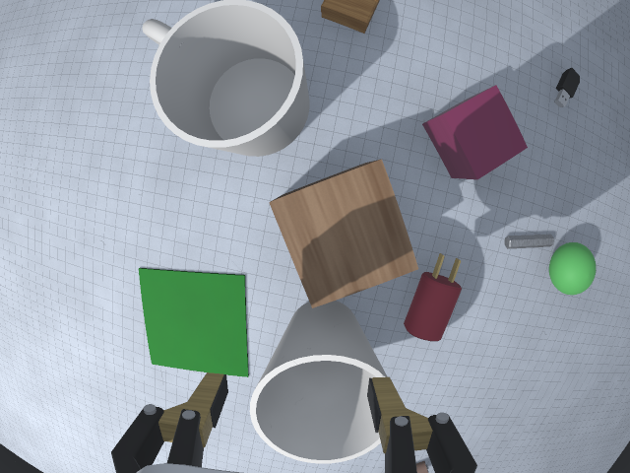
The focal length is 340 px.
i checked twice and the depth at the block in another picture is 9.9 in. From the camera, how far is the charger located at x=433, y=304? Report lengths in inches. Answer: 8
